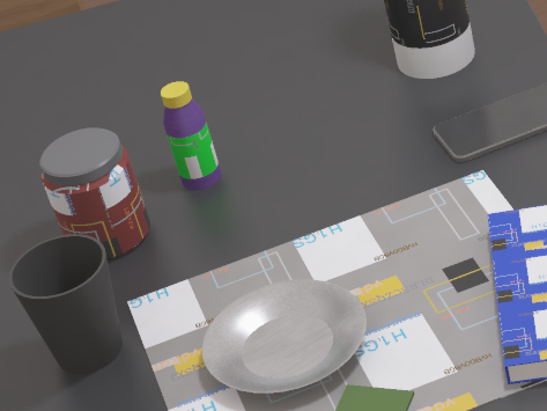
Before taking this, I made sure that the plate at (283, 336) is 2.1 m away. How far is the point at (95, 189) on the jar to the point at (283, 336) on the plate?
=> 0.35 m
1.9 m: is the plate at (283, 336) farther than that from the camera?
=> Yep
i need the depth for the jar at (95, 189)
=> 2.25 m
